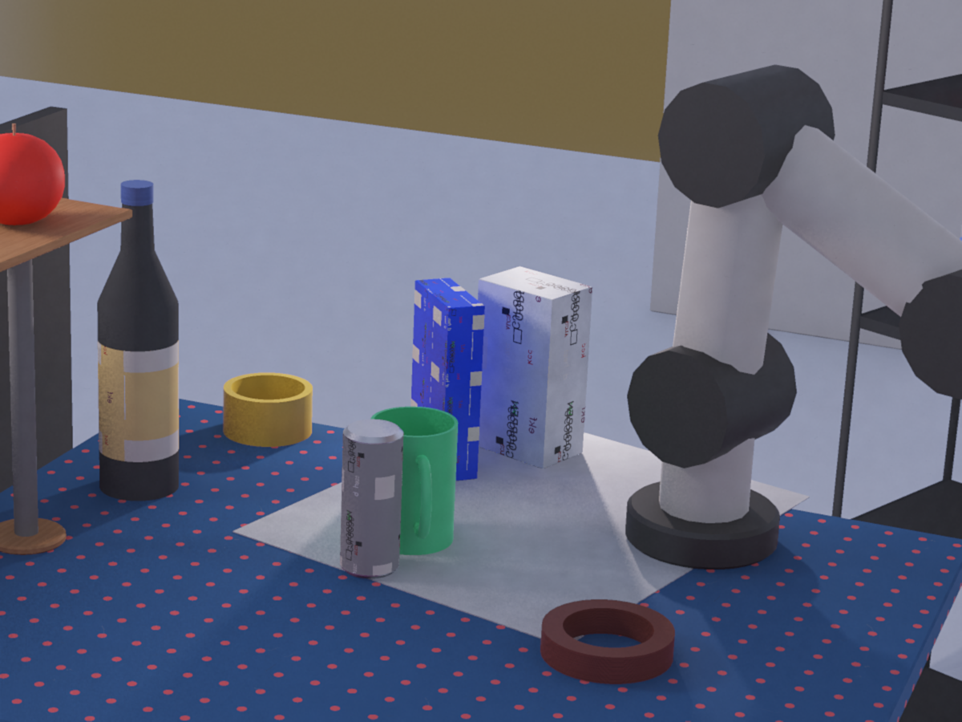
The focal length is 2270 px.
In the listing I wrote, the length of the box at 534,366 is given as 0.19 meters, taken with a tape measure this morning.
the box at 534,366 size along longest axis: 0.19 meters
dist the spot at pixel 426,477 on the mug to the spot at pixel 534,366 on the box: 0.28 meters
